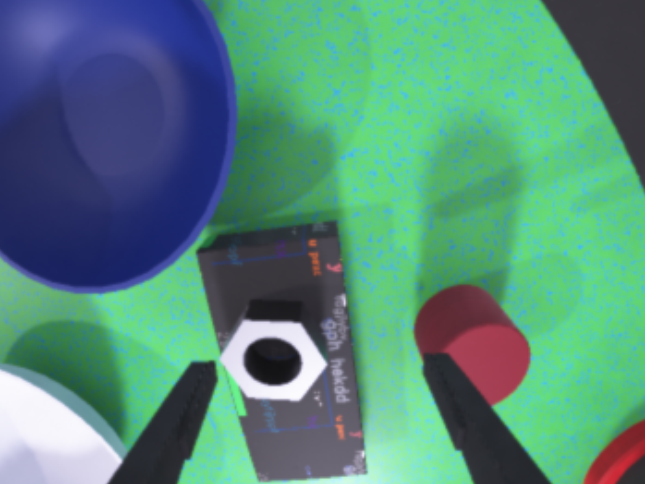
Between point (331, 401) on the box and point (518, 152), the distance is 0.15 meters.
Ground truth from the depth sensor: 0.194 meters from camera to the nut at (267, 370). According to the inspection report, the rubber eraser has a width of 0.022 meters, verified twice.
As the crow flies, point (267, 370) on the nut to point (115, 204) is 0.105 meters.
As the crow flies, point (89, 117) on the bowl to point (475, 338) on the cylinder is 0.202 meters.
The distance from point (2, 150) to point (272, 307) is 0.151 meters.
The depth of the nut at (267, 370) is 0.194 meters.
